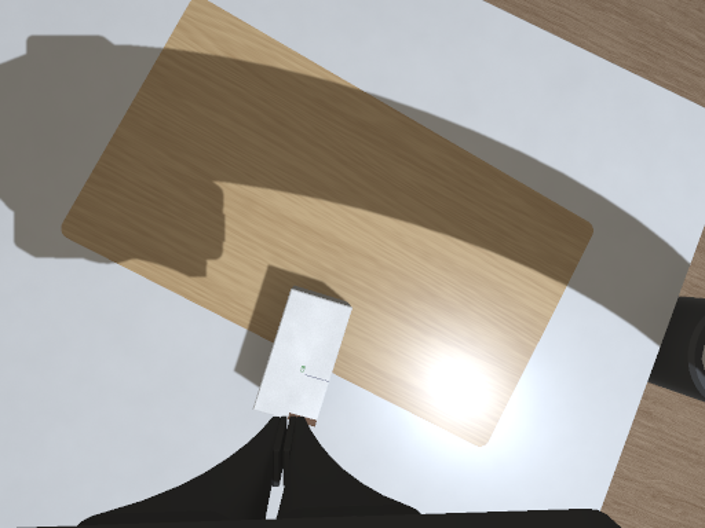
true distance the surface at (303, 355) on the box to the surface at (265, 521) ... 210 millimeters
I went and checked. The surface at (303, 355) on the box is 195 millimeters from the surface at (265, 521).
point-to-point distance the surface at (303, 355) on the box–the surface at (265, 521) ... 195 millimeters
